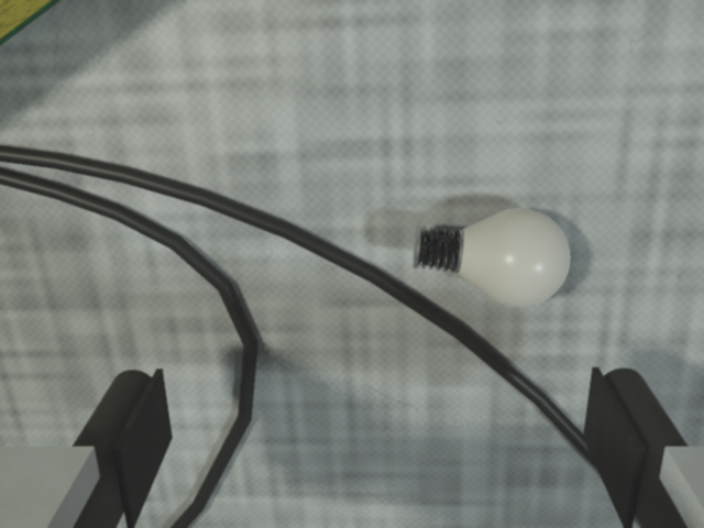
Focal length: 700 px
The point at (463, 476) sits 23cm from the camera.
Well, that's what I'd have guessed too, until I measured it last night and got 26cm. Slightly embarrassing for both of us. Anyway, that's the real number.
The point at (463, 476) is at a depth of 26cm.
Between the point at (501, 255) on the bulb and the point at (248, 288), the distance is 9cm.
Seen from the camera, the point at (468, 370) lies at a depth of 24cm.
